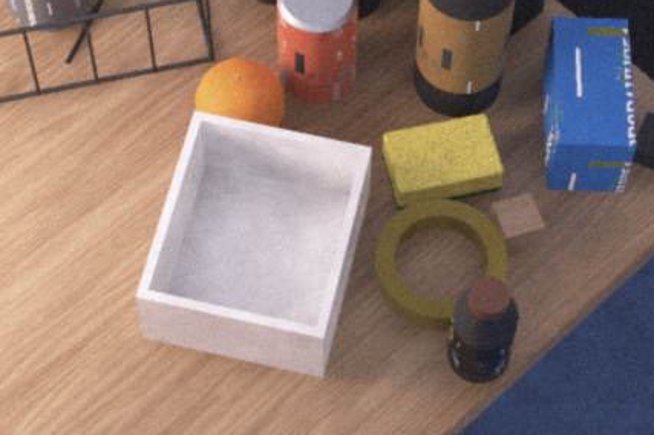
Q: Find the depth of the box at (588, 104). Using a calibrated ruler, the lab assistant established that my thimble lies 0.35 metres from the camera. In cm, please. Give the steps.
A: Real span ≈ 14.3 cm
Edges: (586, 19), (592, 191)
Span in the image = √((592 − 586)² + (191 − 19)²) = 172 px
Focal length ≈ 1830 px
Distance = focal length × real span ÷ span in the image = 1830 × 14.3 ÷ 172 = 152.1 cm
